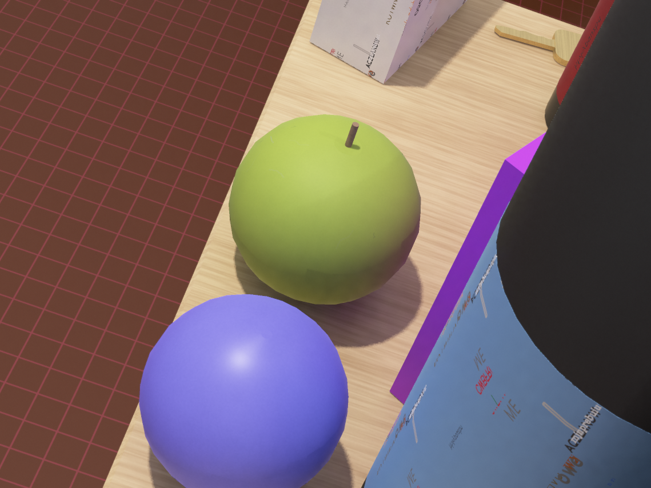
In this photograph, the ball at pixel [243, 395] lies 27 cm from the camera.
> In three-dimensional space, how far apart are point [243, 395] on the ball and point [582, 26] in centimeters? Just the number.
173.7
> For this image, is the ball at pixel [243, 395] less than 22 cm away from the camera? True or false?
false
